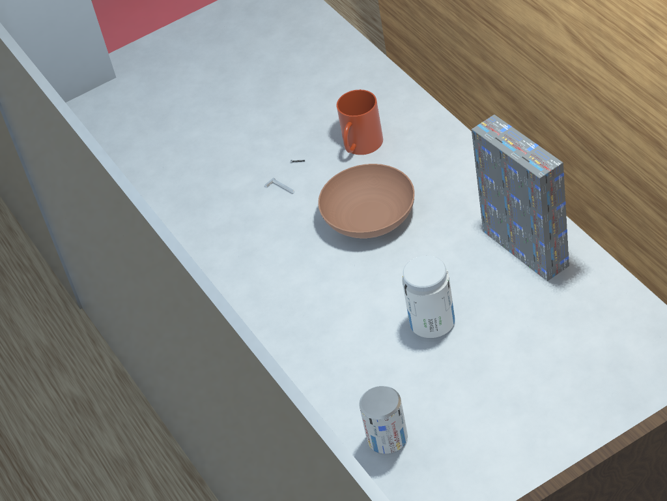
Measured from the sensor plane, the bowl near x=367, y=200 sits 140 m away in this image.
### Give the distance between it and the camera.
About 3.22 m, going by the photo. Is 140 m a typo?

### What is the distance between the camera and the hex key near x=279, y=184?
Its depth is about 3.29 m.

